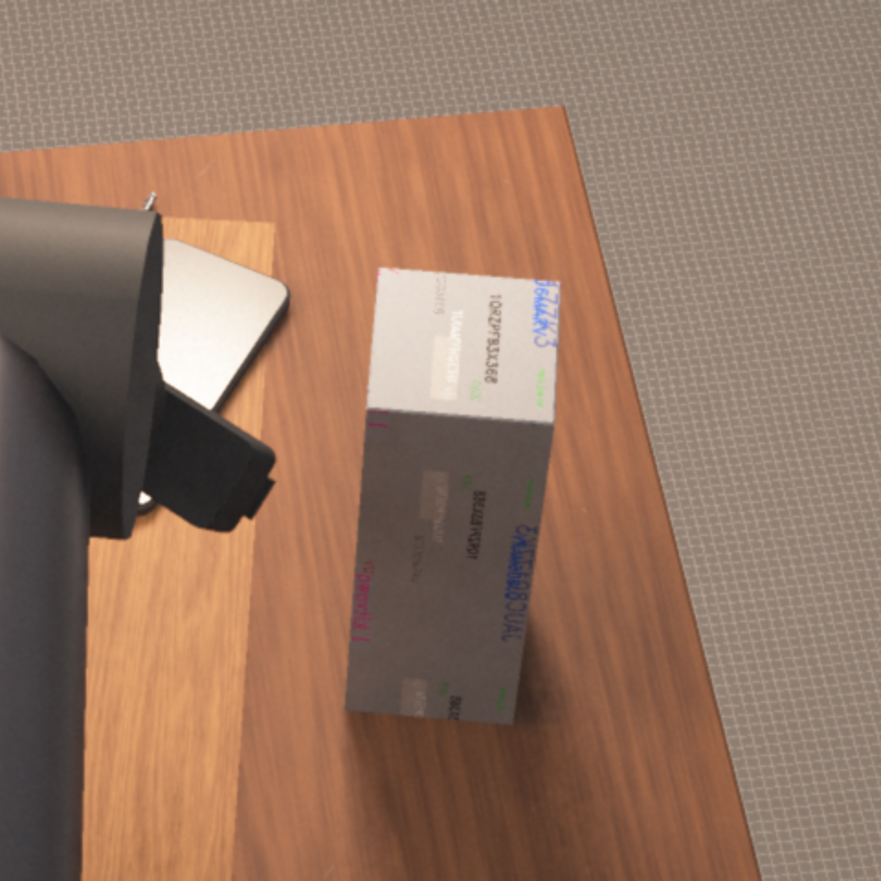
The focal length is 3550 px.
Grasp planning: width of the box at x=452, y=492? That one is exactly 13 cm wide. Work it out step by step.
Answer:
True size = 13.0 cm (from the question)
There's nothing to calculate: the width is 13.0 cm.
